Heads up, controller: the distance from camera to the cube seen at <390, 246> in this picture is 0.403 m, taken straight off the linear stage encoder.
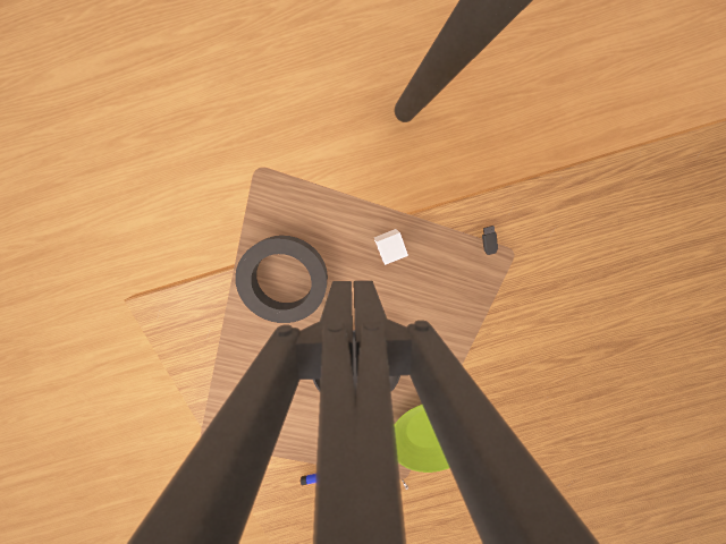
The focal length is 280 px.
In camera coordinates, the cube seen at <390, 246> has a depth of 0.403 m.
